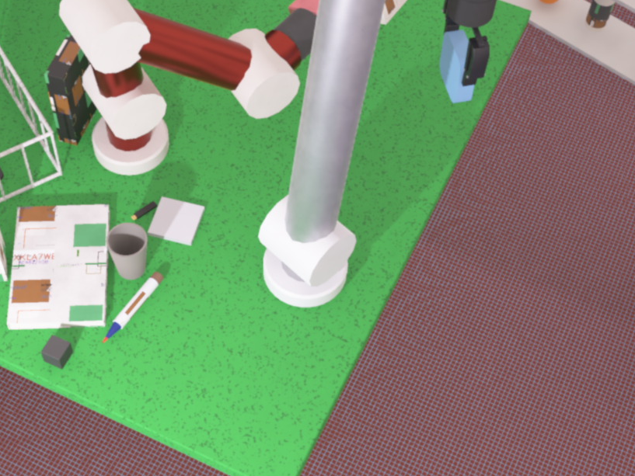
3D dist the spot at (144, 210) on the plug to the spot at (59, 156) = 0.6 feet.
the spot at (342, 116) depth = 5.1 feet.
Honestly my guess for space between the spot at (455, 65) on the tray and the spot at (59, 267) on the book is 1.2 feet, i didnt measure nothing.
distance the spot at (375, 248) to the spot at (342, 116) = 1.4 feet.
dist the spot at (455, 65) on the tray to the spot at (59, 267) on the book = 2.3 feet.
